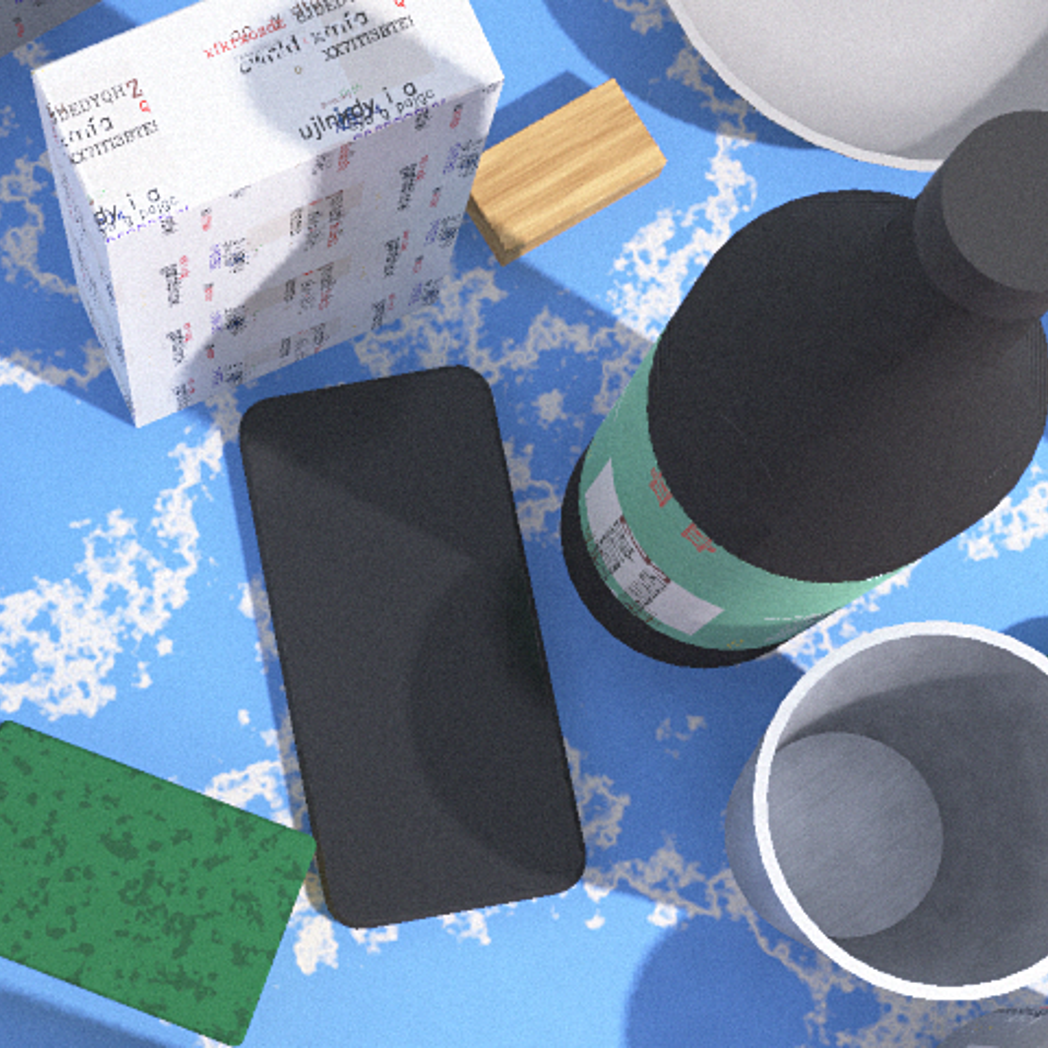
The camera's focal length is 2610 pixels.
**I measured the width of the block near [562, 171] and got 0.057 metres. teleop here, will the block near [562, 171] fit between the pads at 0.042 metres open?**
no

